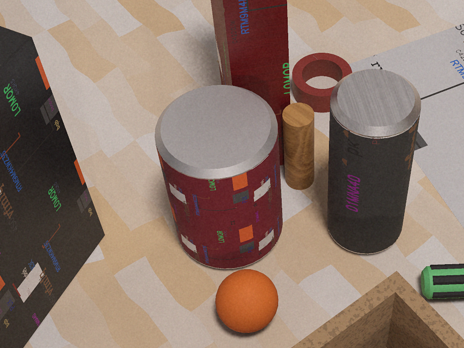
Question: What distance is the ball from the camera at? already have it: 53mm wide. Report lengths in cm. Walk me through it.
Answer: Real span = 5.3 cm (your figure)
Endpoints: (215, 301), (277, 301)
Span in the image = 277 - 215 = 62 px
Focal length ≈ 810 px
Distance from the camera = focal length · real span / span in the image = 810 · 5.3 / 62 = 69.2 cm
